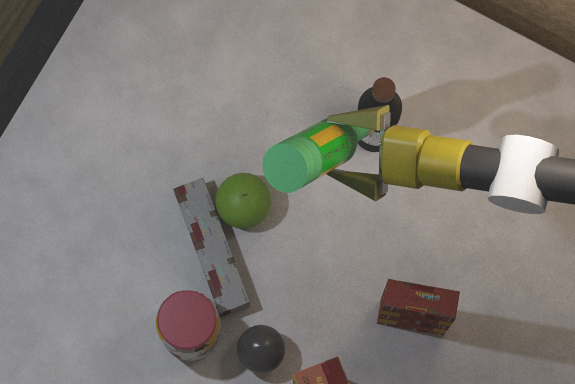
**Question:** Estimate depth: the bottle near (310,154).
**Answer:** 6.6 feet

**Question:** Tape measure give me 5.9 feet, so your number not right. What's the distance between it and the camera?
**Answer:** 5.9 feet

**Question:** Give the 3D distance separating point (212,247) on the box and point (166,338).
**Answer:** 0.5 feet

